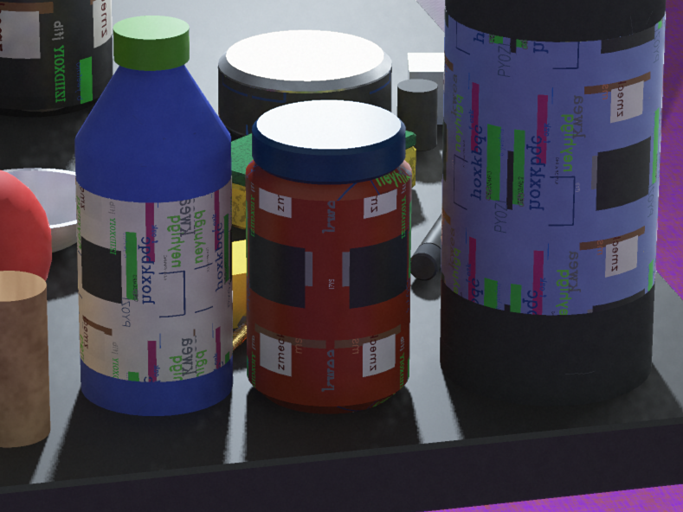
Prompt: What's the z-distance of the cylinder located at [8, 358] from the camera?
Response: 4.6ft

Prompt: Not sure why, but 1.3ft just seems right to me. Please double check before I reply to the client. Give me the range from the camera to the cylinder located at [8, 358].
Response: 4.6ft

